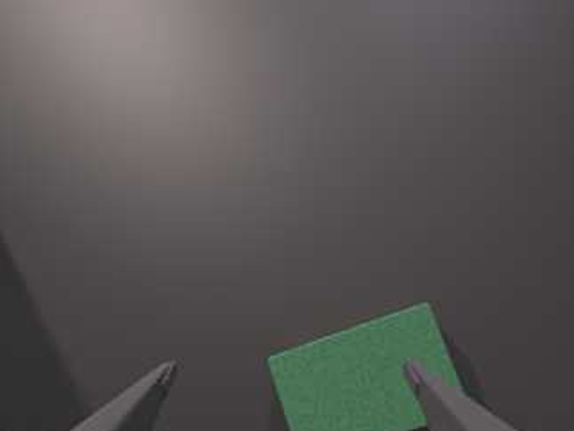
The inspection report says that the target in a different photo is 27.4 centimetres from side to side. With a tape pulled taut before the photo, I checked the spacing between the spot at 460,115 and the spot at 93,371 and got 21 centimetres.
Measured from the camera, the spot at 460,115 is 23.1 centimetres away.
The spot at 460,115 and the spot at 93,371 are 21 centimetres apart.
